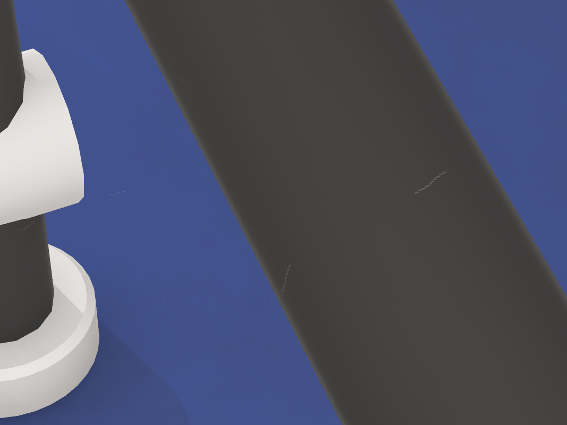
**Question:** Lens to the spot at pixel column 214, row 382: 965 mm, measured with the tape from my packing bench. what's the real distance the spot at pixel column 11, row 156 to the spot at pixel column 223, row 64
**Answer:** 428 mm.

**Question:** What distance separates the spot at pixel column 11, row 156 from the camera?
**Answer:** 848 mm.

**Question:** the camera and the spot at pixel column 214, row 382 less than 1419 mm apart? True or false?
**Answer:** True.

